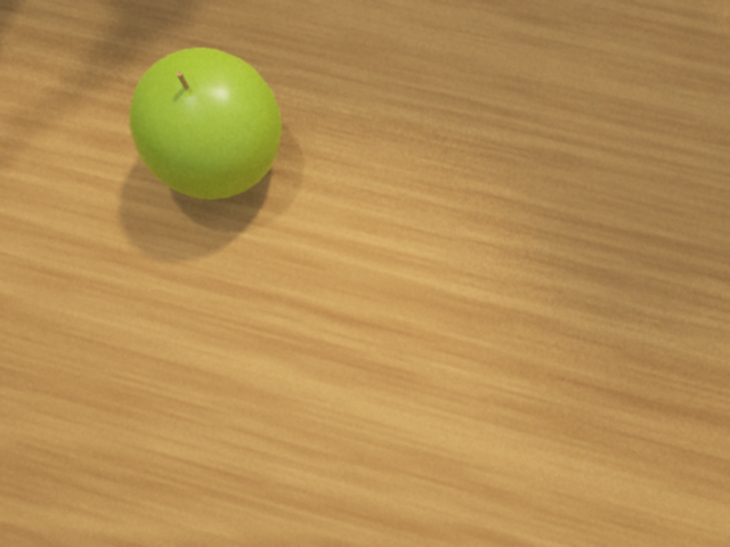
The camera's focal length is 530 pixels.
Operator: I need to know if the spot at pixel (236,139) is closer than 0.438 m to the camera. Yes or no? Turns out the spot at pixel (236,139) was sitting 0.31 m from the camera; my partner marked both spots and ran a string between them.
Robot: Yes.
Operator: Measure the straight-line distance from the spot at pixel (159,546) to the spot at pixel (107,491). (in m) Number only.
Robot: 0.046
